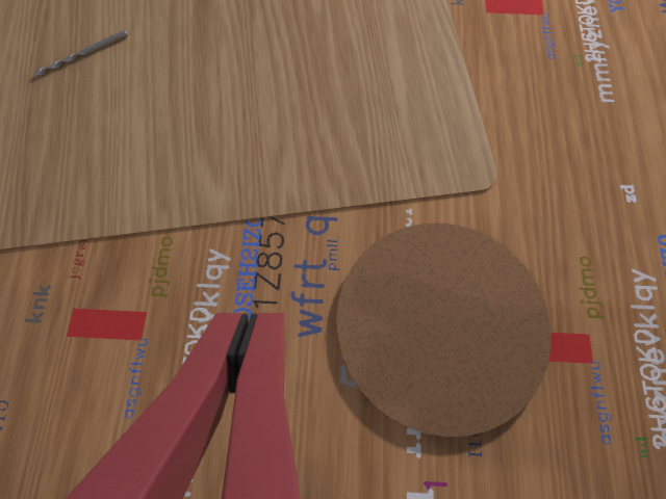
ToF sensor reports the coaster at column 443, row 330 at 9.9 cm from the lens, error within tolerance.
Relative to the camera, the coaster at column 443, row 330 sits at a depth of 9.9 cm.
